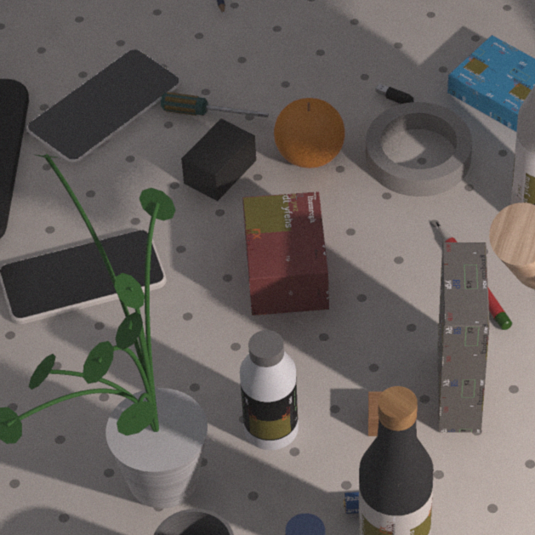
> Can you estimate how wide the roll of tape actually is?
approx. 0.1 meters
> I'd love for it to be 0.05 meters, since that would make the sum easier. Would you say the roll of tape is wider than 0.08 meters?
yes
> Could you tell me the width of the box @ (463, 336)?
approx. 0.04 meters
